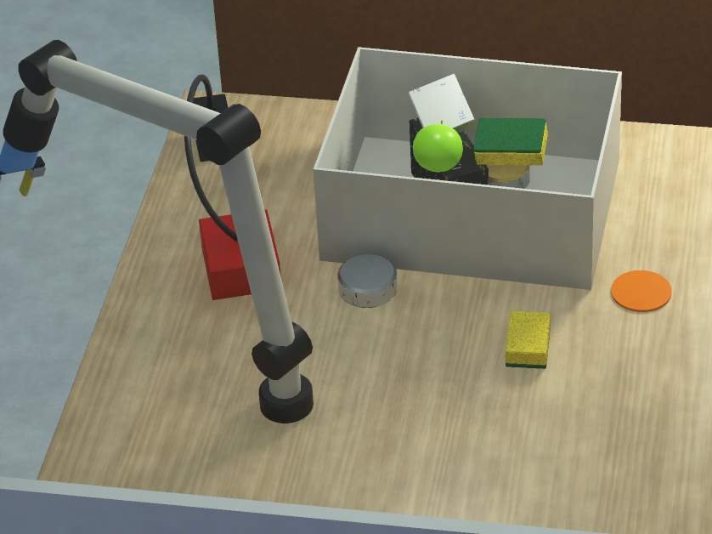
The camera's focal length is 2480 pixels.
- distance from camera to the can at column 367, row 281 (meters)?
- About 3.53 m.
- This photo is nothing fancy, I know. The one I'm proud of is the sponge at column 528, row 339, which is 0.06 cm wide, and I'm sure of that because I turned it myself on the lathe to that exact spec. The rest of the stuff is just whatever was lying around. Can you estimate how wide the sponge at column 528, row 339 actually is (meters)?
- Roughly 0.06 m. The 0.06 cm figure must have the wrong number or unit.
